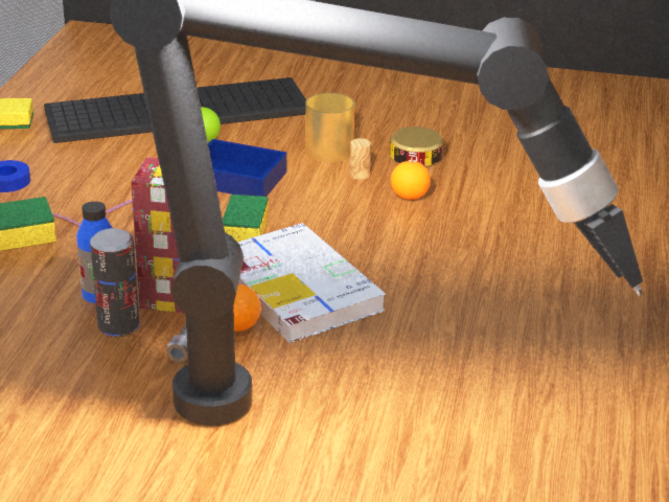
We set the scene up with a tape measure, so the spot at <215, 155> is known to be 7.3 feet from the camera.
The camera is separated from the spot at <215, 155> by 7.3 feet.
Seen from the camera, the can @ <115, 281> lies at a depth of 5.7 feet.
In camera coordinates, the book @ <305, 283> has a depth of 6.1 feet.
